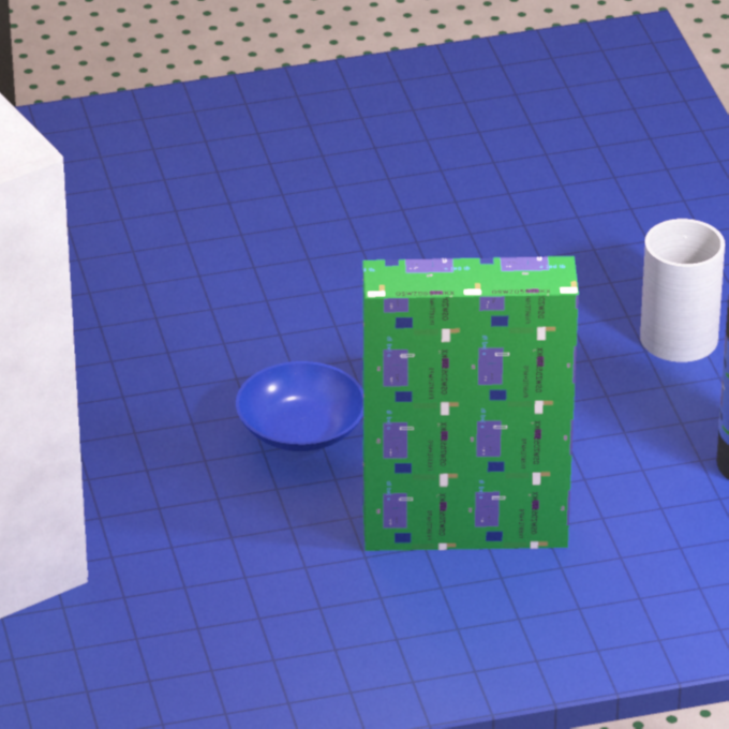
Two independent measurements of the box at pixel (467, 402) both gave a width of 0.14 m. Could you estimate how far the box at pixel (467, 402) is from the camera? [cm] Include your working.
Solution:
Actual span ≈ 14.0 cm, as given
Opposite edges: (364, 404), (574, 402)
Span in the image = √((574 − 364)² + (404 − 402)²) = 210 px
Focal length ≈ 3870 px
Distance from the camera = focal length × actual span ÷ span in the image = 3870 × 14.0 ÷ 210 = 258.0 cm
